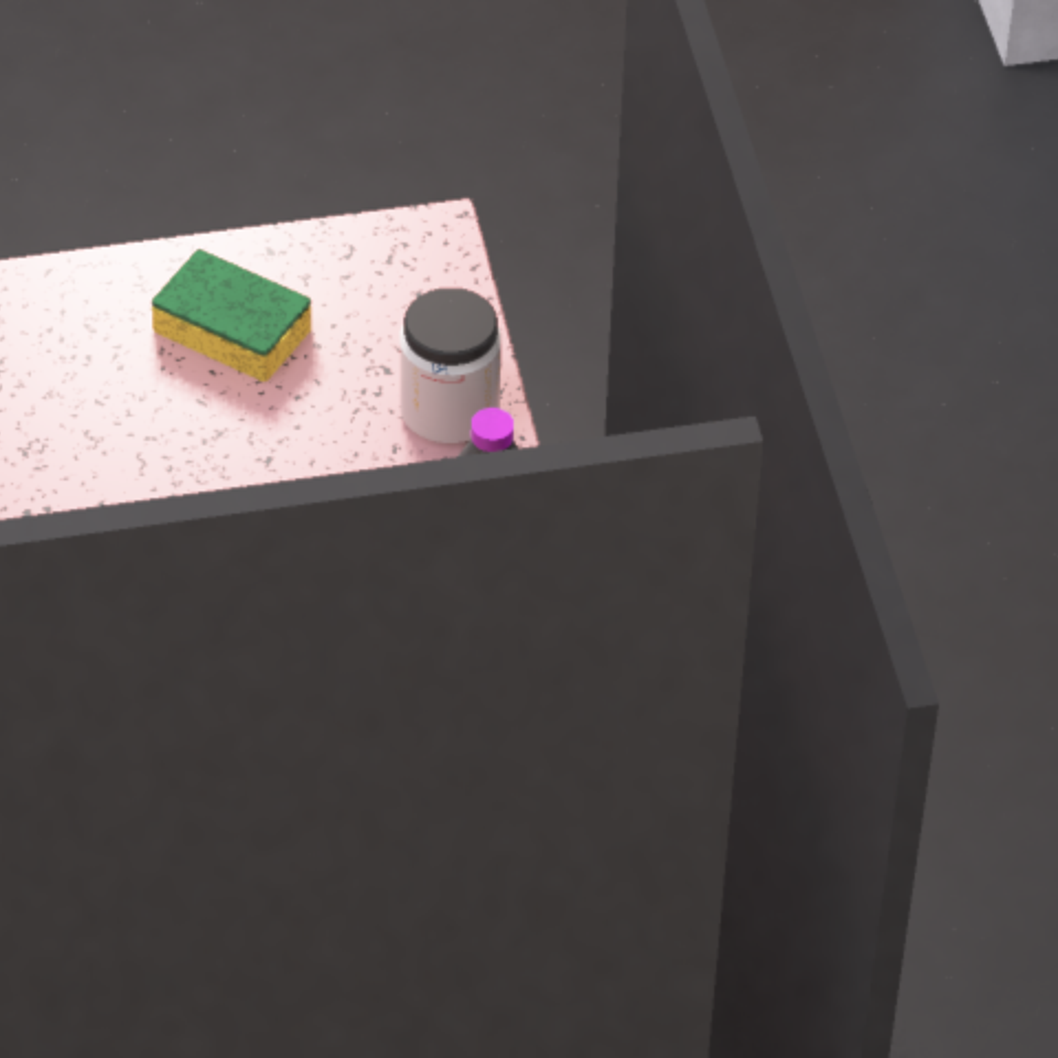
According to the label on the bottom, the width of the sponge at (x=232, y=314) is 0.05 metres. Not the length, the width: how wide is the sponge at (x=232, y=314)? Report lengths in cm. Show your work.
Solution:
Real size = 5.0 cm (given)
No estimate is needed, so the answer is 5.0 cm.
